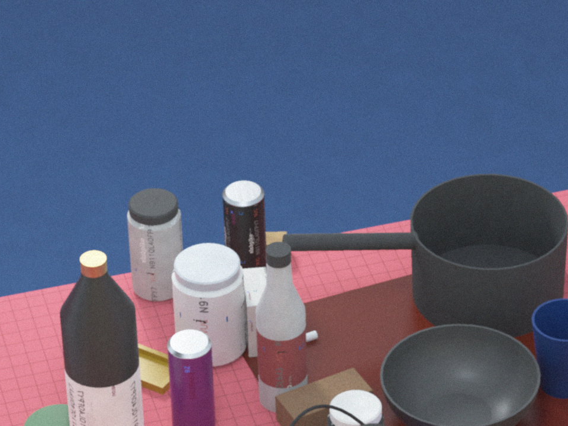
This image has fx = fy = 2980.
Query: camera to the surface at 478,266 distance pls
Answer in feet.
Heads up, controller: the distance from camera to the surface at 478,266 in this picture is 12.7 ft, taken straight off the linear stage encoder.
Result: 12.7 ft.
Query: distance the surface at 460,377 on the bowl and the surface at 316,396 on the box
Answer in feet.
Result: 0.6 ft.
